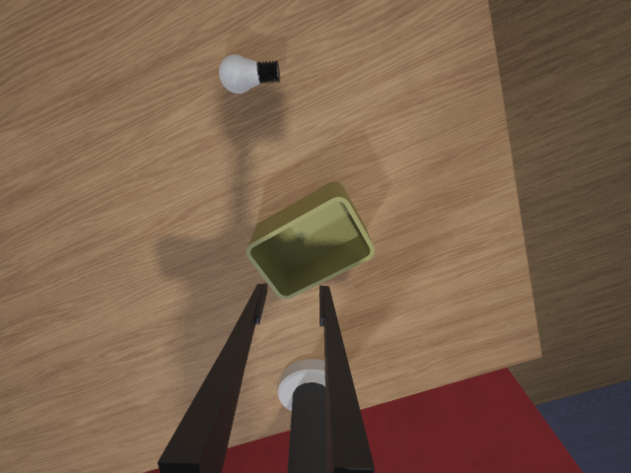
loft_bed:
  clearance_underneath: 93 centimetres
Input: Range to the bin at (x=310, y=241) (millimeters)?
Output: 336 millimetres
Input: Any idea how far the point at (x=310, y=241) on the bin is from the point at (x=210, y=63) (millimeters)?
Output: 190 millimetres
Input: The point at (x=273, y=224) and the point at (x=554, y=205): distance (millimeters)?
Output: 1195 millimetres
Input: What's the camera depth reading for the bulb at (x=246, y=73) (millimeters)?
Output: 247 millimetres
